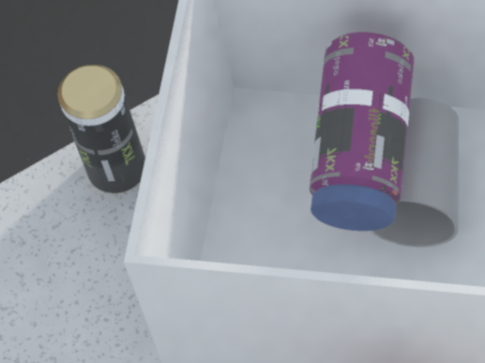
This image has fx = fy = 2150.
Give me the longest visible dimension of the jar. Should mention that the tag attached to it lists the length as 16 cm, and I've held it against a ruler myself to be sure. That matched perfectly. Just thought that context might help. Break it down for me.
True span = 16.0 cm, as given
No estimate is needed, so the answer is 16.0 cm.
